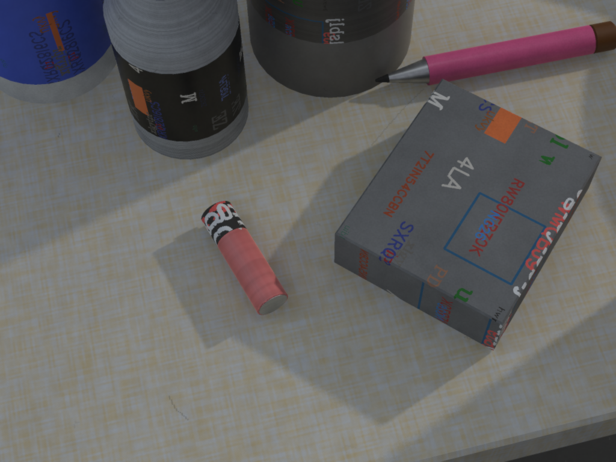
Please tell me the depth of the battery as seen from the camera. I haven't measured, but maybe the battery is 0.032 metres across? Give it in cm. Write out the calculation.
Real size ≈ 1.4 cm
Edge pixels: (229, 266), (258, 248)
Size in pixels = sqrt((258 - 229)^2 + (266 - 248)^2) = 34 px
Focal length ≈ 1100 px
Depth = focal length * real size / size in pixels = 1100 * 1.4 / 34 = 45.3 cm
